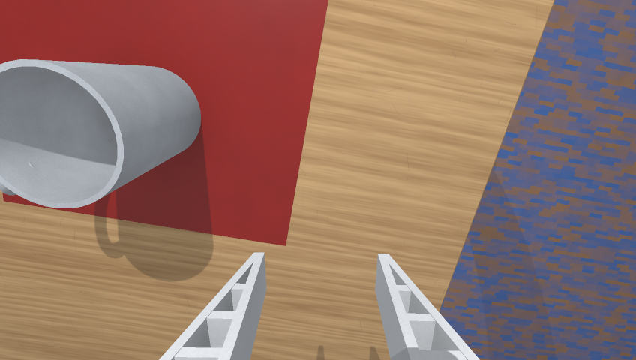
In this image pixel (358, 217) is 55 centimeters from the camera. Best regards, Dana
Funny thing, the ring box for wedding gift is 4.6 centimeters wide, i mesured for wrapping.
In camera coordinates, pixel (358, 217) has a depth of 55 centimeters.
